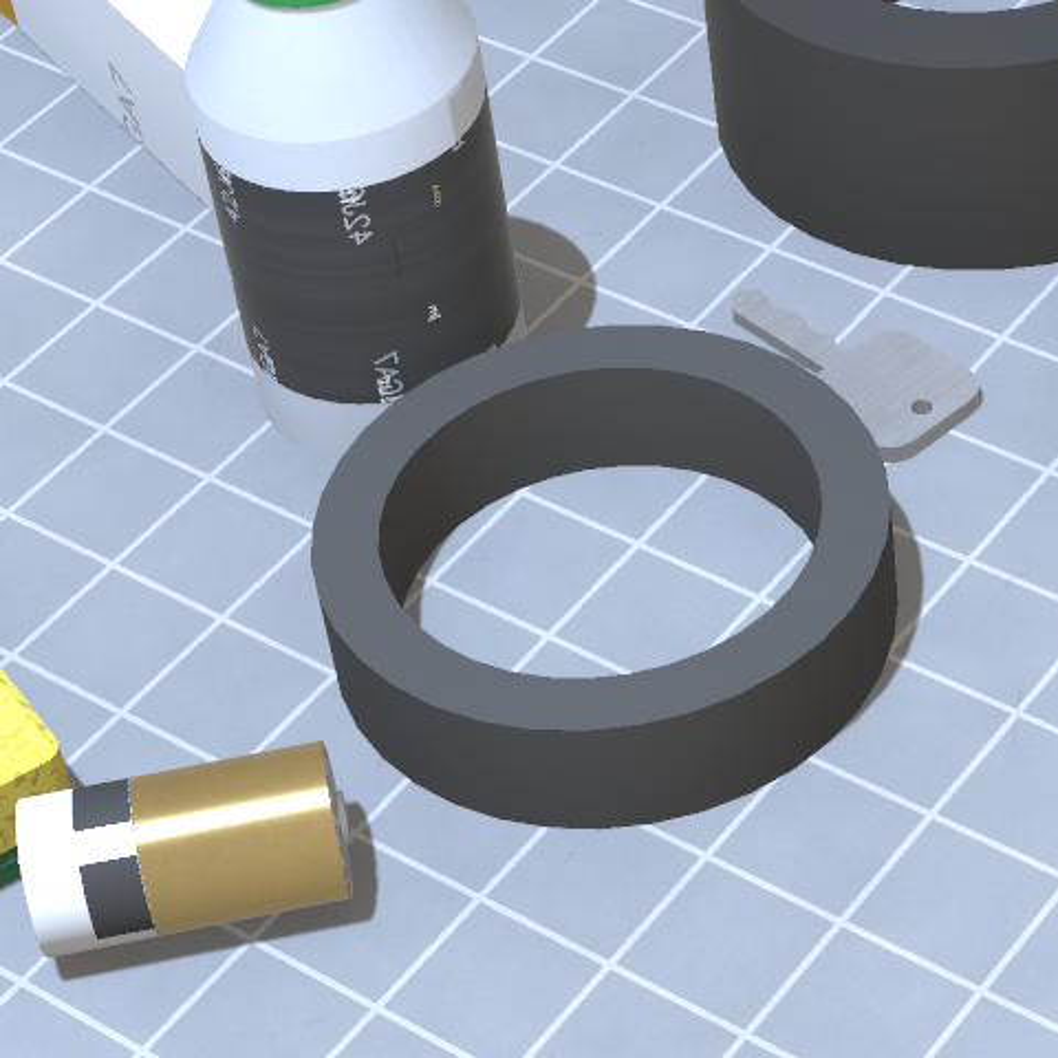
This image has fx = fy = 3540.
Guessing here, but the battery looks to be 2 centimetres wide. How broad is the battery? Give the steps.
Depth ≈ 56.5 cm
Edge pixels: (169, 769), (200, 927)
Size in pixels = sqrt((200 - 169)^2 + (927 - 769)^2) = 161 px
Physical size = depth * size in pixels / focal length = 56.5 * 161 / 3540 = 2.6 cm
